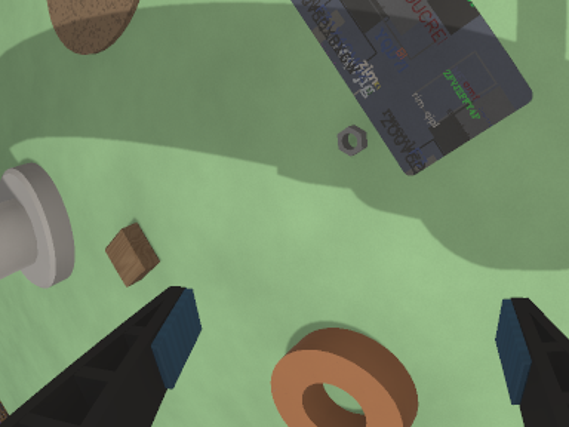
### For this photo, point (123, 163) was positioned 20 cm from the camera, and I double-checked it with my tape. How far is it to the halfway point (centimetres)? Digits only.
10

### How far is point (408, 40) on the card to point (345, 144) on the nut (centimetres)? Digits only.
3

